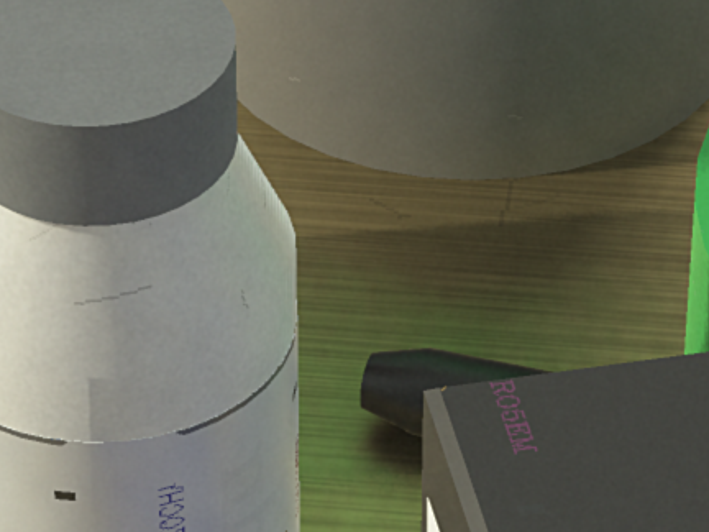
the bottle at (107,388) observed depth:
18.1 in
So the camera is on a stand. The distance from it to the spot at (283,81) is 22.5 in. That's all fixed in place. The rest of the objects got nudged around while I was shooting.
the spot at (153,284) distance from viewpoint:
17.5 in
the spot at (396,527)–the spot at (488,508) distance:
10.5 in
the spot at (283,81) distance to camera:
22.5 in
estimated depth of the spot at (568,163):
22.5 in
